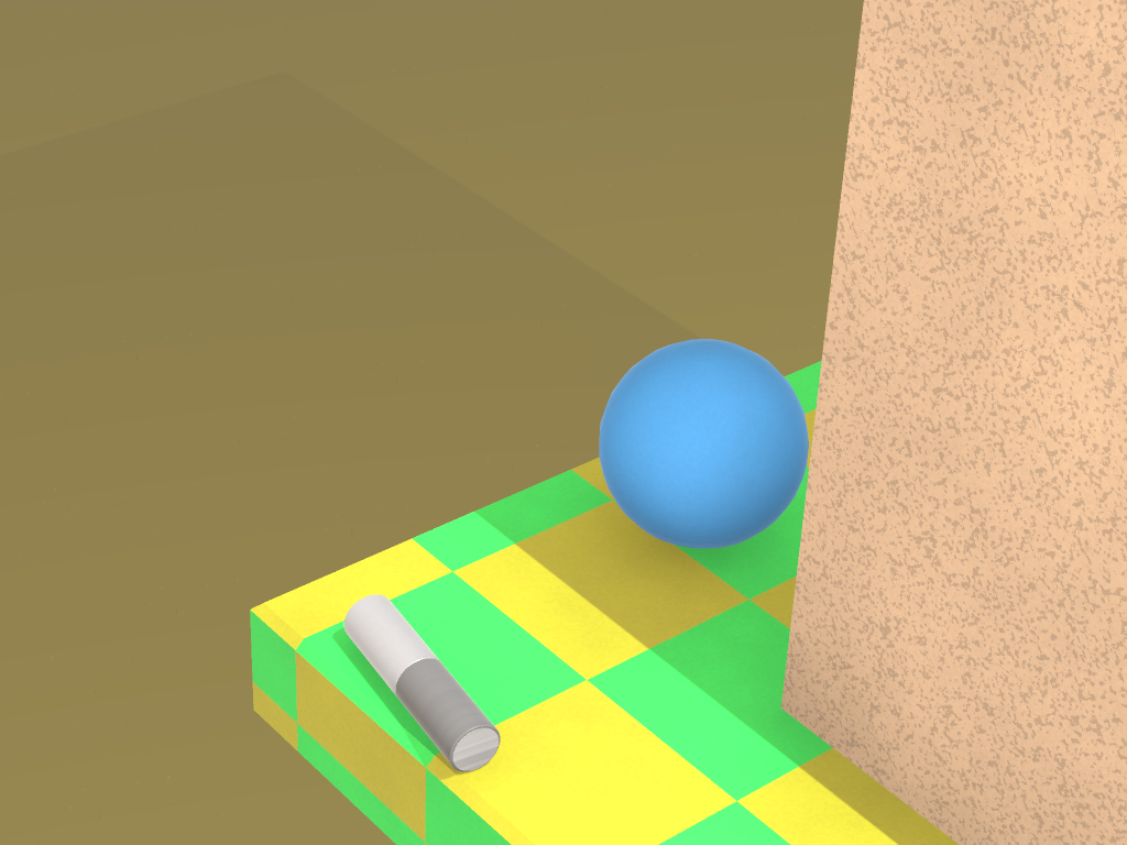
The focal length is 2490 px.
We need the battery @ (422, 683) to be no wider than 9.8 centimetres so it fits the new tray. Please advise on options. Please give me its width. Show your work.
Depth: about 46.1 cm
Edges: (400, 699), (443, 665)
Apparent size = sqrt((443 - 400)^2 + (699 - 665)^2) = 55 px
True size = depth * apparent size / focal length = 46.1 * 55 / 2490 = 1.0 cm
